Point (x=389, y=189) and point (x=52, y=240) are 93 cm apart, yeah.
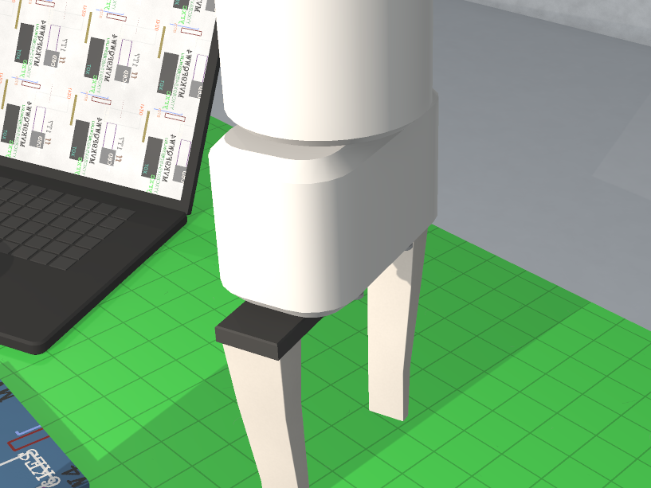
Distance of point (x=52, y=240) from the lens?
132.7 cm.
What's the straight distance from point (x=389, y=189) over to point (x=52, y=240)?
Straight line: 93 cm.
